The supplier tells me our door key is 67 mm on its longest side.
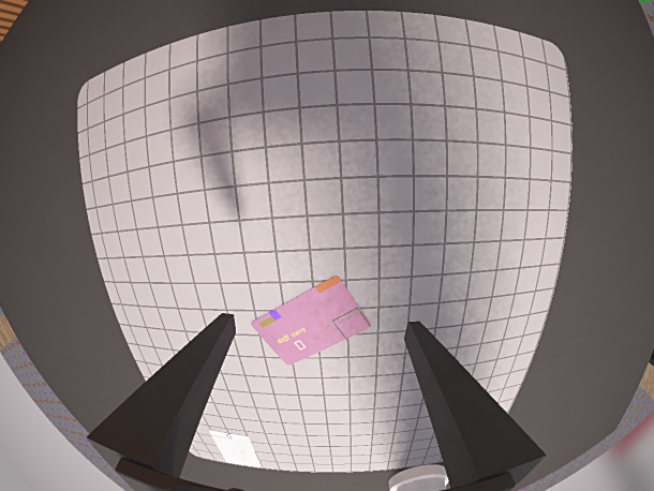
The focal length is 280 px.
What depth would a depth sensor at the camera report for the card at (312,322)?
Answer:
Approx. 220 mm.
